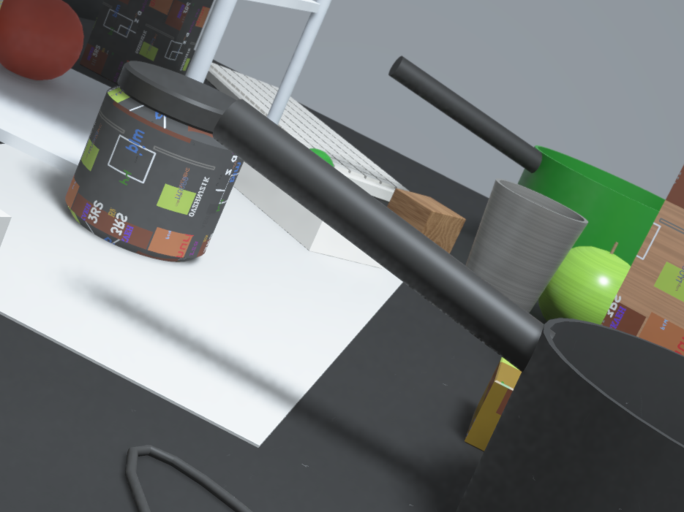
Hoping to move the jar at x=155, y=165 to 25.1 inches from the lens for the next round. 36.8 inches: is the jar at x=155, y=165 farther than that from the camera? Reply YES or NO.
NO.
